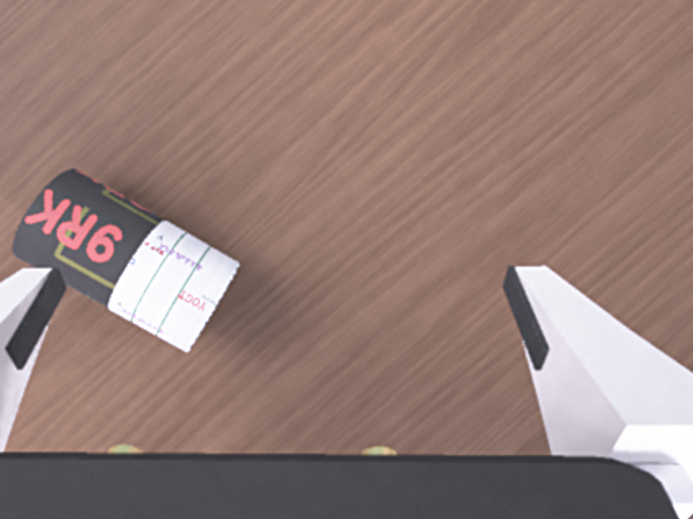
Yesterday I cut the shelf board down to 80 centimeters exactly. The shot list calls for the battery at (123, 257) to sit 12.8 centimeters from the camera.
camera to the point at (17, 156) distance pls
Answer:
17 centimeters.
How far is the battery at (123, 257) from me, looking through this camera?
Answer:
14.8 centimeters.
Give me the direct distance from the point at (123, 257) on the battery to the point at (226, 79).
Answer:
7.2 centimeters.
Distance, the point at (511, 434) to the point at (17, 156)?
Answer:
20.7 centimeters.
